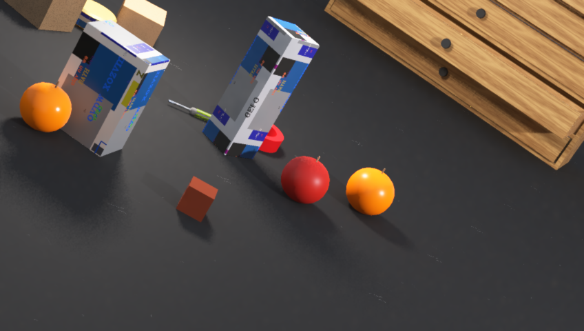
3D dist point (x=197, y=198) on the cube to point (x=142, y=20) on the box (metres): 0.61
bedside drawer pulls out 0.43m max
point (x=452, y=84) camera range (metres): 3.07
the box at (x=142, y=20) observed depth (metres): 1.98
